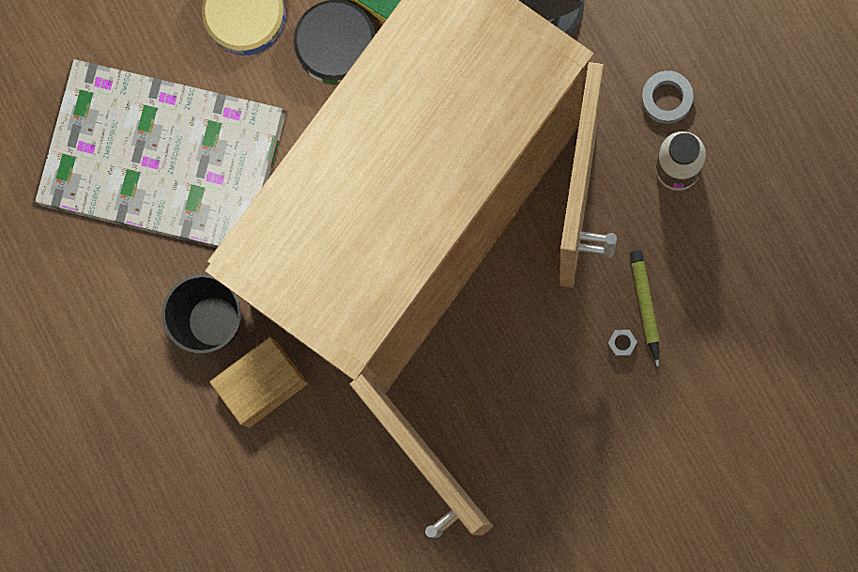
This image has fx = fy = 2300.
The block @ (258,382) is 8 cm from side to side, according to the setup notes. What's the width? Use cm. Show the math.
Real size = 8.0 cm (given)
Answer: 8.0 cm
